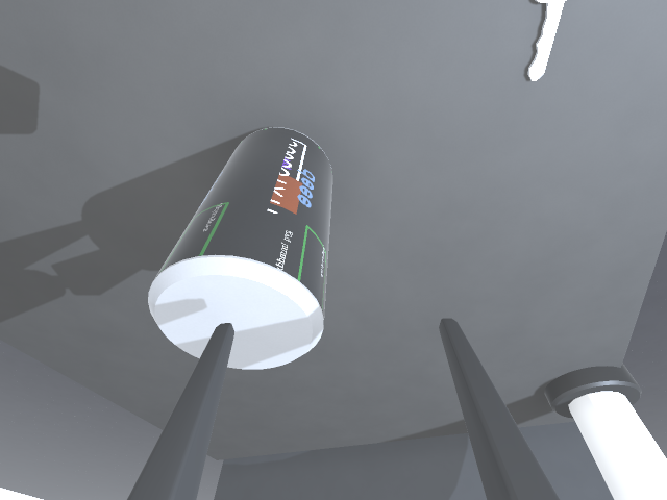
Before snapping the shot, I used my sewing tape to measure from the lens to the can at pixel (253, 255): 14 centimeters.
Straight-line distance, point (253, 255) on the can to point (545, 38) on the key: 23 centimeters.
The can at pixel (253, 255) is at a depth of 14 centimeters.
